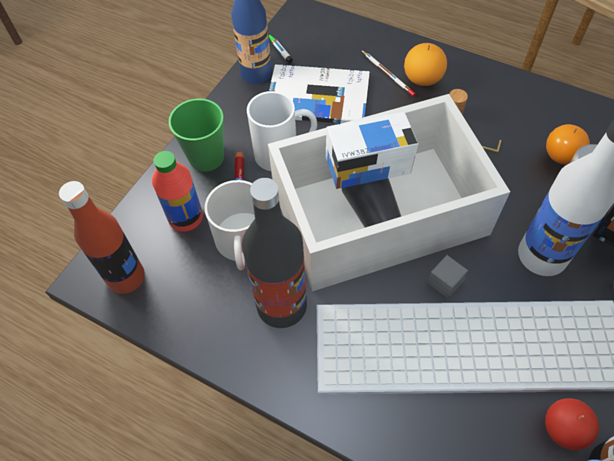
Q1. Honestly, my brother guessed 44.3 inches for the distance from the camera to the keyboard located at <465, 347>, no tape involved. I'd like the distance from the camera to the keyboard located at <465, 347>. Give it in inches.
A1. 33

